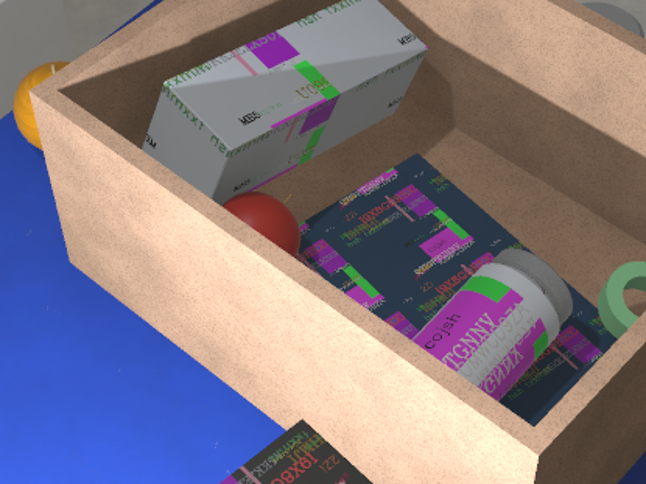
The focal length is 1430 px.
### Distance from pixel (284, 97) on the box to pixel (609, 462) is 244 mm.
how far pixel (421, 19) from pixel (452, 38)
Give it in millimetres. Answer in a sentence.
It comes to 23 mm.

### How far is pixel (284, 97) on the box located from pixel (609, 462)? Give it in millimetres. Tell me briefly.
Straight line: 244 mm.

